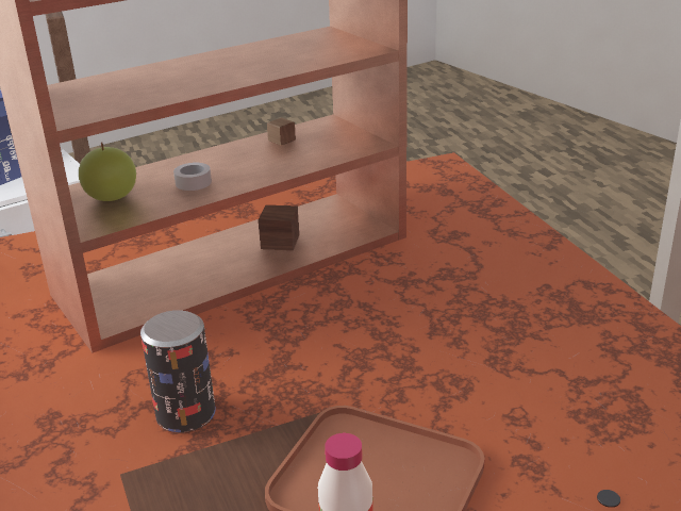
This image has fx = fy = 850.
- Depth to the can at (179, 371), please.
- 880 millimetres.
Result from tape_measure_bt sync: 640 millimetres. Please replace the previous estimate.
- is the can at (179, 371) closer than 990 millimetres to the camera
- Yes.
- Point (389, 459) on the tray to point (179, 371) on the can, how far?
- 172 millimetres.
